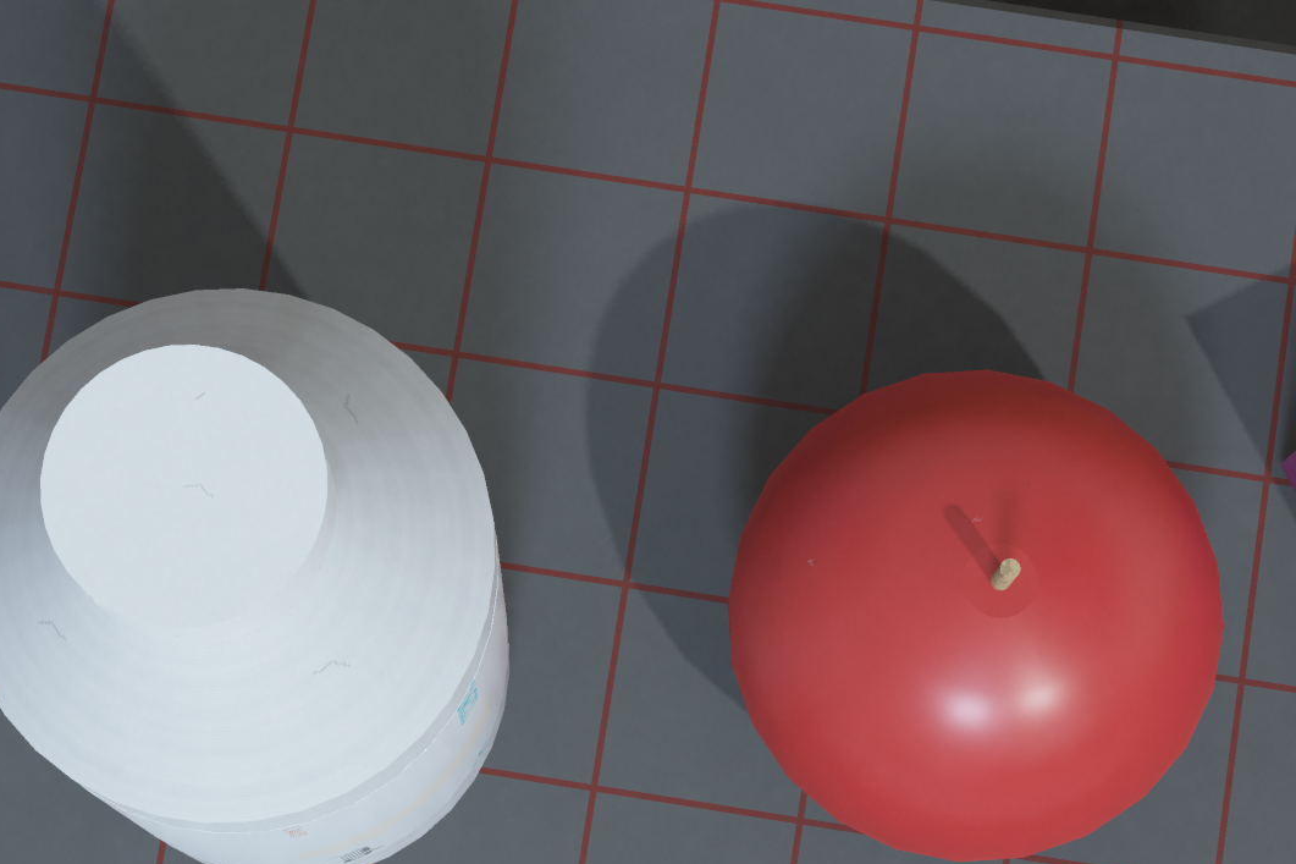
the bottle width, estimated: 62 mm.
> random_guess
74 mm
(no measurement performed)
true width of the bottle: 62 mm.
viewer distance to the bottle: 362 mm.
